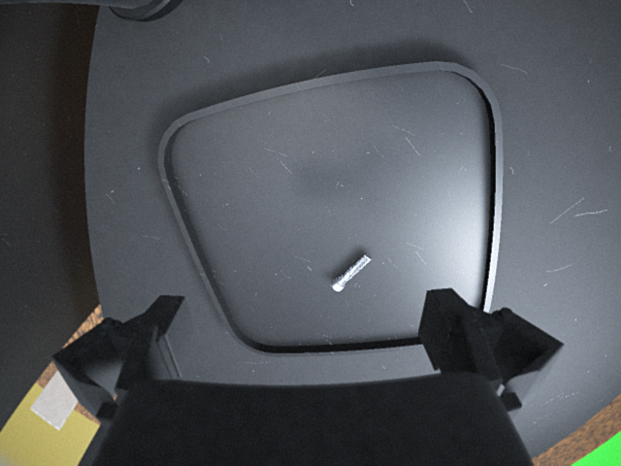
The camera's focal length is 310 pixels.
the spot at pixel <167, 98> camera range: 24 cm.
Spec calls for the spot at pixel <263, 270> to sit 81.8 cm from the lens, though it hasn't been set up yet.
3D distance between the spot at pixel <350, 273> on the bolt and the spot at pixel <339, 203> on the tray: 6.7 cm.
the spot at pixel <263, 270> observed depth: 31.1 cm.
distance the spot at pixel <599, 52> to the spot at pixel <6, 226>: 80.2 cm.
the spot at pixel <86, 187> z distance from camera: 29.7 cm.
